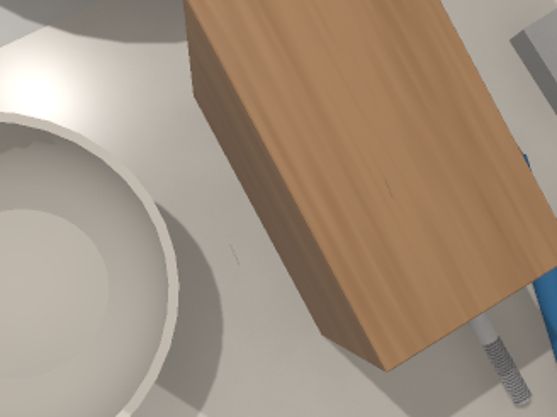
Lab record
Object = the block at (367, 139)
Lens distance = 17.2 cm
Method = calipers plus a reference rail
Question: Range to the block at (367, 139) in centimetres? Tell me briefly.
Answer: It's 17.2 cm away.

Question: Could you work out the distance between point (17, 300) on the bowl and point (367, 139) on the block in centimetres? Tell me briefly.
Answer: 17.1 cm

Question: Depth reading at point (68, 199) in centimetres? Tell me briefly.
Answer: The camera is 25.2 cm from point (68, 199).

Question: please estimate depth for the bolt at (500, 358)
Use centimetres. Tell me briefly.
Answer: 26.4 cm.

